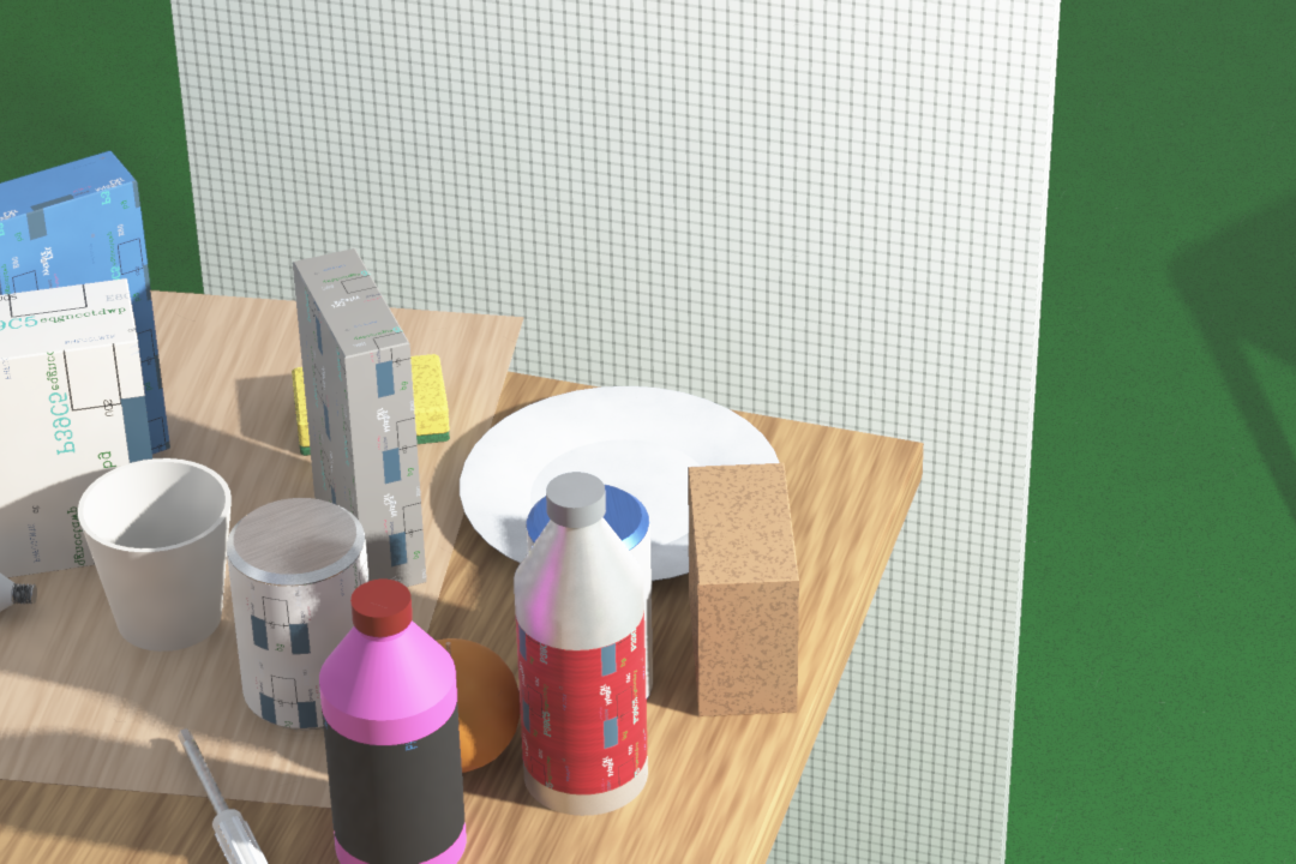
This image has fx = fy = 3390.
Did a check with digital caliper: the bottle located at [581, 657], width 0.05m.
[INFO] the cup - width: 0.06m
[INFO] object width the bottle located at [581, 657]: 0.05m
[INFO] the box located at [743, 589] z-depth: 1.38m
